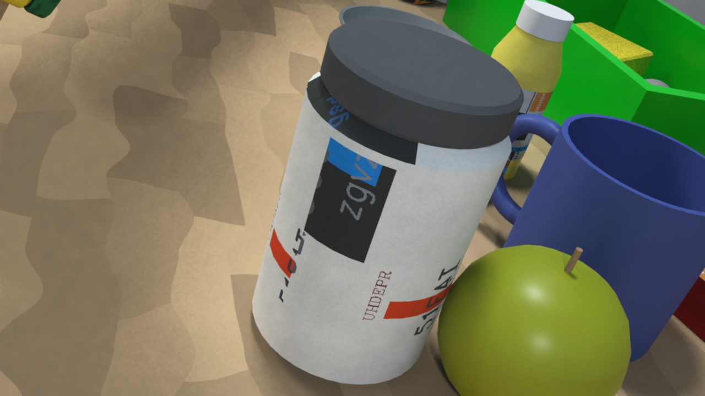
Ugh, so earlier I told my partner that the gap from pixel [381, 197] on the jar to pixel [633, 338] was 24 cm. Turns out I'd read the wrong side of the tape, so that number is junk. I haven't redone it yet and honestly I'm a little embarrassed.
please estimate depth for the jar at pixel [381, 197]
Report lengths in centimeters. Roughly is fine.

22 cm

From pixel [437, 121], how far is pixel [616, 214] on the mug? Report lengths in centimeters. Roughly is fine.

12 cm

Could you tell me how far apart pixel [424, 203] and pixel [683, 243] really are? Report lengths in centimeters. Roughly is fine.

13 cm

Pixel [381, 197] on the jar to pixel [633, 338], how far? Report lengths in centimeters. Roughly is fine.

16 cm

